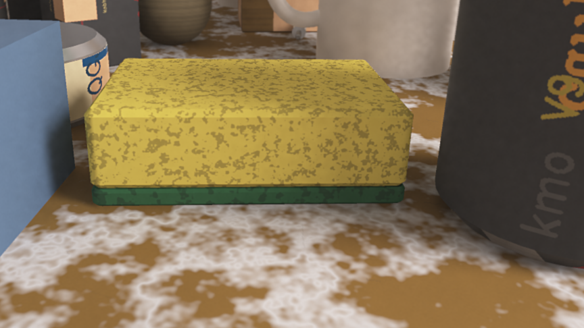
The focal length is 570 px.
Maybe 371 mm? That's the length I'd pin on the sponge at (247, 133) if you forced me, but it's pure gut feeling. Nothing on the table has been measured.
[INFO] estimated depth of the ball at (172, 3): 363 mm
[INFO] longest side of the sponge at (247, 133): 100 mm
